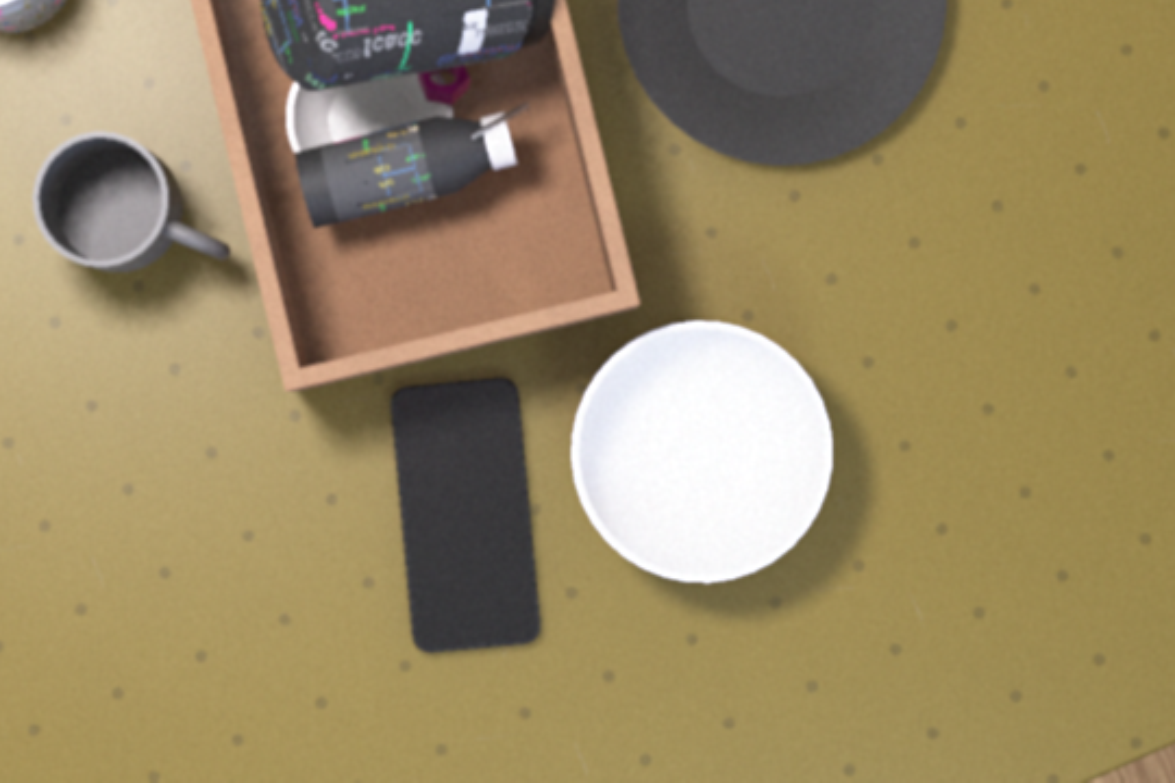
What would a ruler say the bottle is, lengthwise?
0.12 m
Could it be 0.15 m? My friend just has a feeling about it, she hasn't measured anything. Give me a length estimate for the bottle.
0.12 m
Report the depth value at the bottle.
2.54 m
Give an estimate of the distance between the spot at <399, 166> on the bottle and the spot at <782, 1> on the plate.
0.25 m
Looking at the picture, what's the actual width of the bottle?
0.04 m
